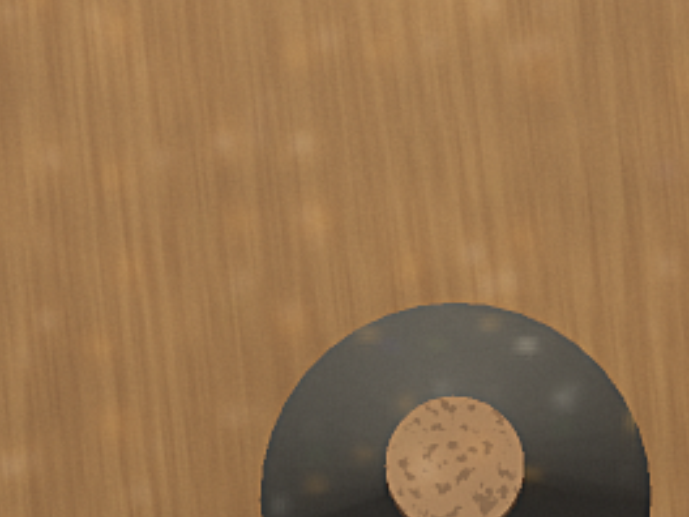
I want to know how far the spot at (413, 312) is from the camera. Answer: 214 centimeters
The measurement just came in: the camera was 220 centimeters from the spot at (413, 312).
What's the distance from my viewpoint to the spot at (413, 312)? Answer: 220 centimeters
